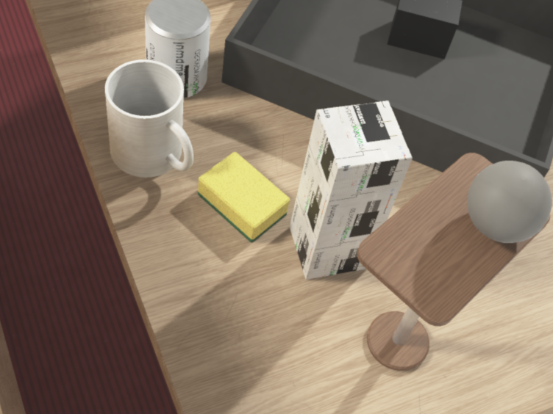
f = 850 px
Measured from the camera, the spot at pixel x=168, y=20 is 0.95m away.
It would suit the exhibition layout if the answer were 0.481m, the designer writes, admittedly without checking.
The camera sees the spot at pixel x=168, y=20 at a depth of 0.95m.
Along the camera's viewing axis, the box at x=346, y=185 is 0.768m out.
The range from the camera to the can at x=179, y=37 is 0.941m.
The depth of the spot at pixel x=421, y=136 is 0.981m.
